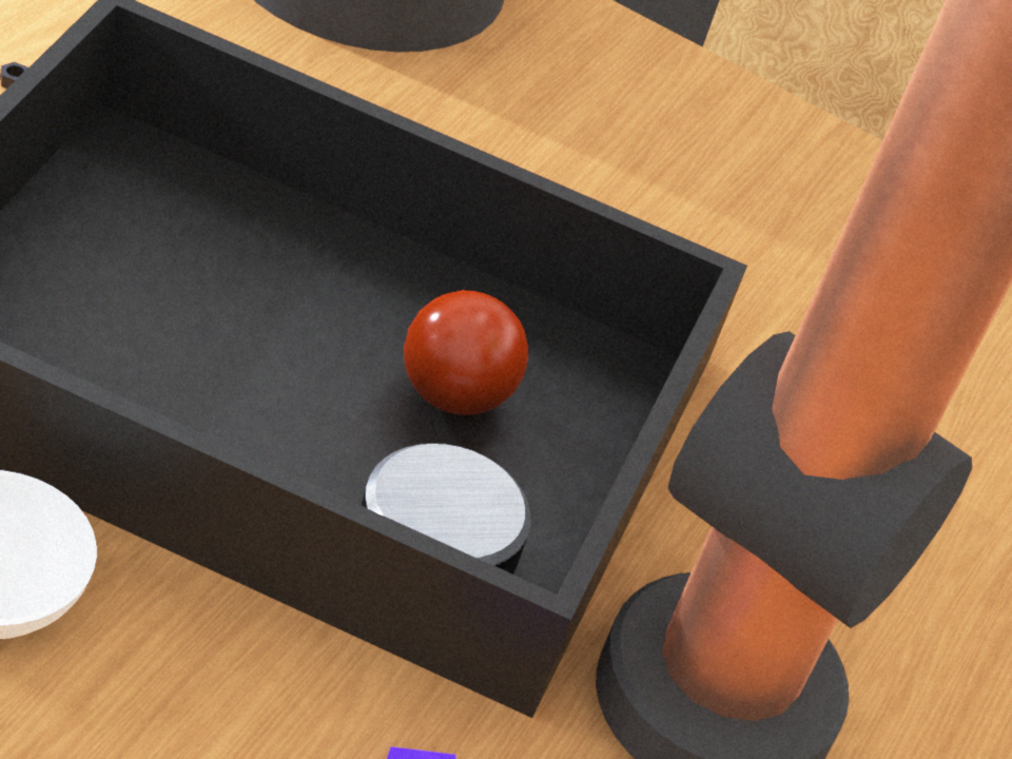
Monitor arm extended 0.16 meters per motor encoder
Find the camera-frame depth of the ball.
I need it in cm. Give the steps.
True size ≈ 6.5 cm
Edges: (404, 353), (527, 353)
Size in pixels = 527 − 404 = 123 px
Focal length ≈ 2360 px
Distance = focal length × true size ÷ size in pixels = 2360 × 6.5 ÷ 123 = 124.7 cm
